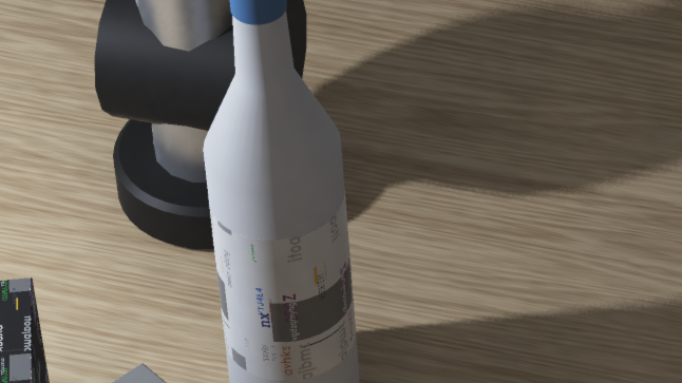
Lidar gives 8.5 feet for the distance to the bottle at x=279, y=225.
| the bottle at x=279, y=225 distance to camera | 8.5 feet |
